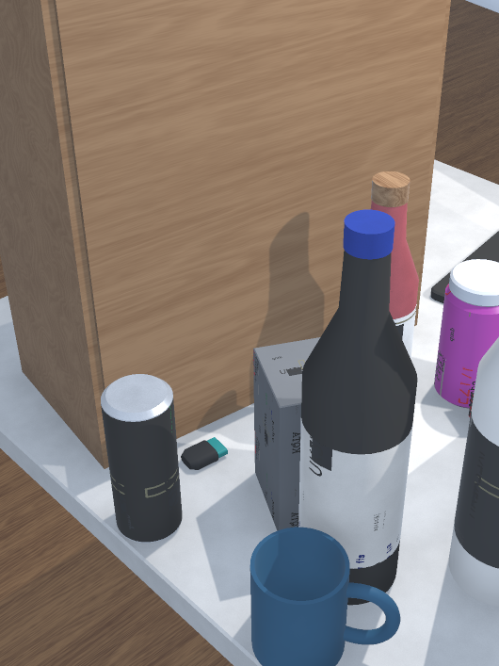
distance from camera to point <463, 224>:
46.4 inches
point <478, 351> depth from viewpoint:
33.5 inches
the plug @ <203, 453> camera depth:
32.9 inches
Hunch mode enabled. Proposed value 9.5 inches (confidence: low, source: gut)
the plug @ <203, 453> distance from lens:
32.9 inches
